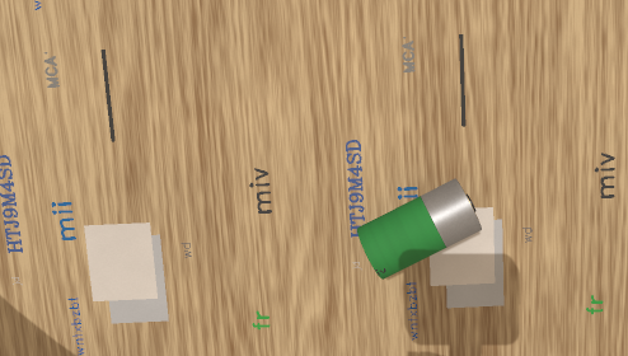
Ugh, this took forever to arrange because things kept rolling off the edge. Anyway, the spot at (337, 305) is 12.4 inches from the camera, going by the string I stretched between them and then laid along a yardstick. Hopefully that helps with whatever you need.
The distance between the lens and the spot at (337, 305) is 12.4 inches.
